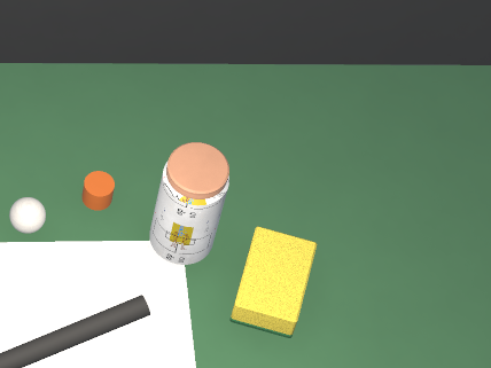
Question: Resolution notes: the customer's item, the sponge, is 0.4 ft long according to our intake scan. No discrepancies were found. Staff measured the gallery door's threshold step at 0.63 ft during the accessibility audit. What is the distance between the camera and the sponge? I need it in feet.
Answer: 8.2 ft

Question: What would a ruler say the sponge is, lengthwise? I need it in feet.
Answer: 0.4 ft

